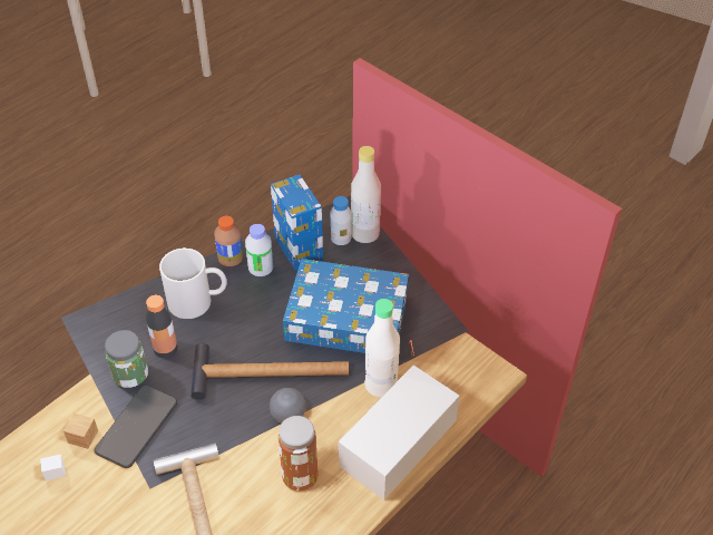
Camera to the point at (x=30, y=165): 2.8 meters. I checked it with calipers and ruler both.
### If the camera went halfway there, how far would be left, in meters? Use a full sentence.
That would be 1.4 meters.

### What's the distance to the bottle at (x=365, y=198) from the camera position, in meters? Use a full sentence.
The z-distance from the camera to the bottle at (x=365, y=198) is 1.8 meters.

